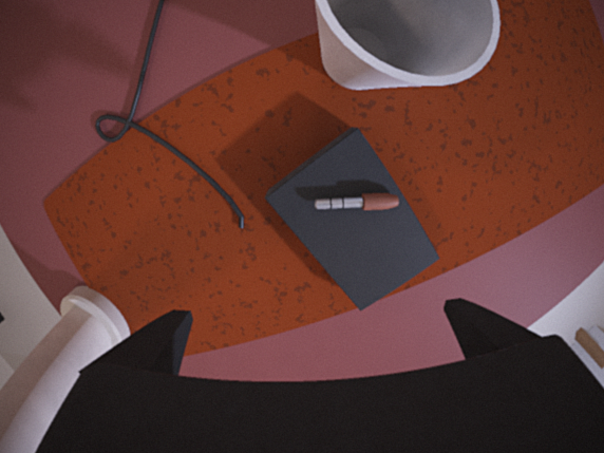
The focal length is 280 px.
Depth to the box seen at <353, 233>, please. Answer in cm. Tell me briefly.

Maybe 18.7 cm.

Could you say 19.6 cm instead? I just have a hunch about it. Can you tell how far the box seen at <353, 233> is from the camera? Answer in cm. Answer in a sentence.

I'd say 18.7 cm.

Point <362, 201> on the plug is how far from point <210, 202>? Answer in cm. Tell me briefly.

About 11 cm, straight-line.

